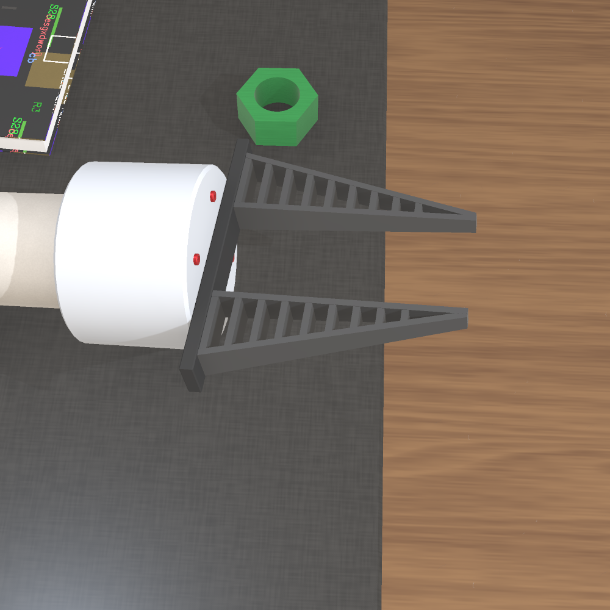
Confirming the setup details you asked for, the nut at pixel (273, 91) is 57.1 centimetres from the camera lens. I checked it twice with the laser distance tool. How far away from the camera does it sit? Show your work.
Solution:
Depth = 57.1 cm (as stated)
There's nothing to calculate: the depth is 57.1 cm.
